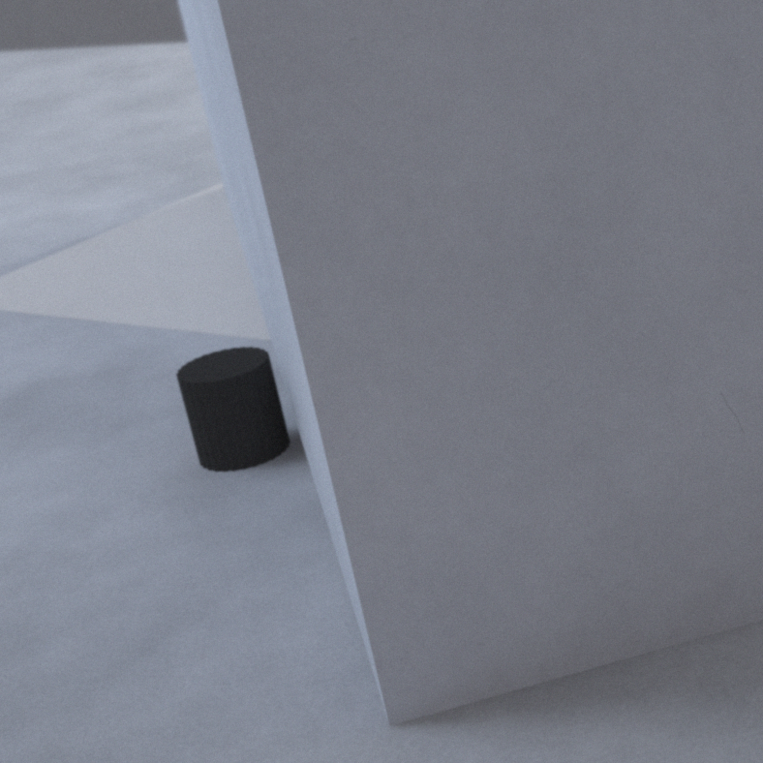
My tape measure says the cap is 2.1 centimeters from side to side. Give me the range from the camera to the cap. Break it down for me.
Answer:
Actual size = 2.1 cm (as stated)
Edge pixels: (188, 420), (279, 398)
Size in the image = sqrt((279 - 188)^2 + (420 - 398)^2) = 94 px
Focal length: about 1790 px
Distance = focal length * actual size / size in the image = 1790 * 2.1 / 94 = 40.0 cm
